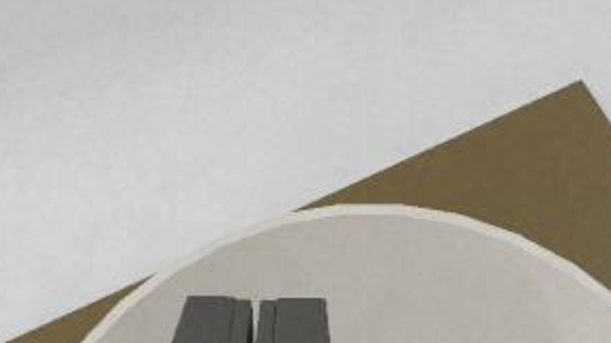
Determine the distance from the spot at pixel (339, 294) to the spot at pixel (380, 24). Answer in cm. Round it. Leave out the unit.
12
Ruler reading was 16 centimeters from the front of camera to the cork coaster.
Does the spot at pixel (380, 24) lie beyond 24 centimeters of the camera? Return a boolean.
True
